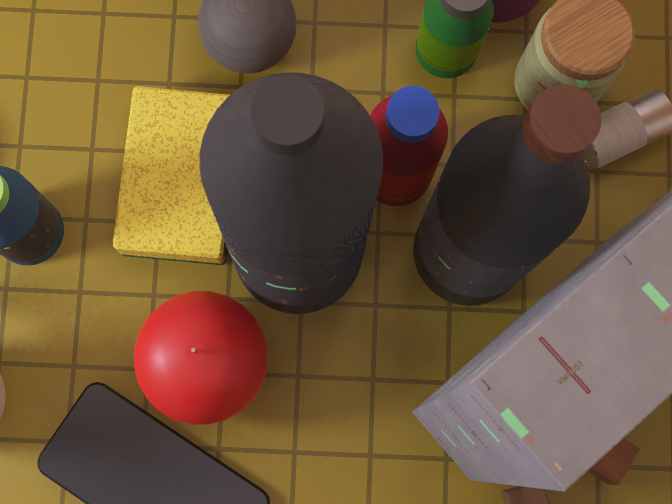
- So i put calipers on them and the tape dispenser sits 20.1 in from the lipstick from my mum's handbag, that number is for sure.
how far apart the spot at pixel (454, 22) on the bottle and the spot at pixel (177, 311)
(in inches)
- My estimate is 9.8 in.
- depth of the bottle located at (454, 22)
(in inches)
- Roughly 27.8 in from the viewpoint.
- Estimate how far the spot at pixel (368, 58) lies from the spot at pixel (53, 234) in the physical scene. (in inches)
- Roughly 9.8 in in a straight line.
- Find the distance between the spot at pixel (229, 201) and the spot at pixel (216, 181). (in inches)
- About 0.5 in apart.
